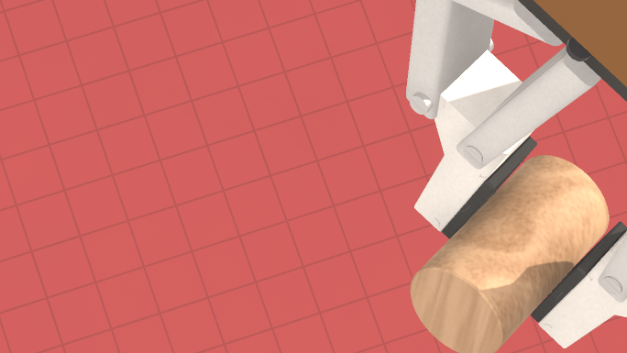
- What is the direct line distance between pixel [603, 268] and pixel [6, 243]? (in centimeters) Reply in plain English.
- Close to 99.6 cm.
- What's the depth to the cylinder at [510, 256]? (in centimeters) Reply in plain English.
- 50.1 cm.
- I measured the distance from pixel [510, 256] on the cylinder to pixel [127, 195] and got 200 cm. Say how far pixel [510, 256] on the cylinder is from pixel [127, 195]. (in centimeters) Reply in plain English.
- It comes to 200 cm.
